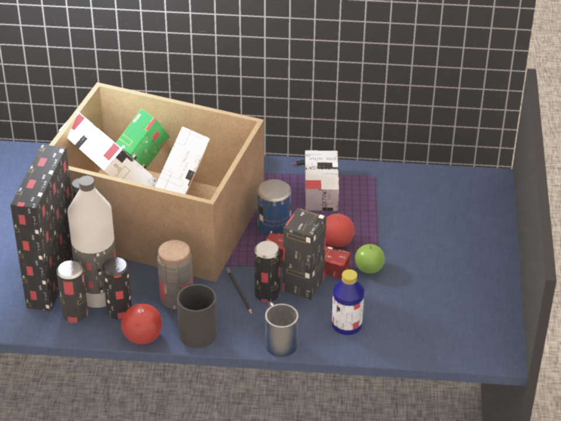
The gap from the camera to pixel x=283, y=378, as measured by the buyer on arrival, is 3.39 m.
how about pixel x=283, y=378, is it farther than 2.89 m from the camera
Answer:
yes
